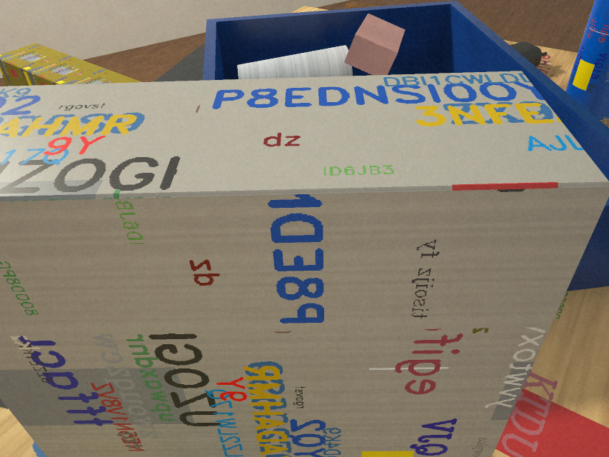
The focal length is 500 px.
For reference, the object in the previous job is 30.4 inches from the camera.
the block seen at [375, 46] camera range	18.2 inches.
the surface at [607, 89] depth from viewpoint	19.5 inches.
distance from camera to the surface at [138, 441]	7.1 inches.
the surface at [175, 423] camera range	6.7 inches.
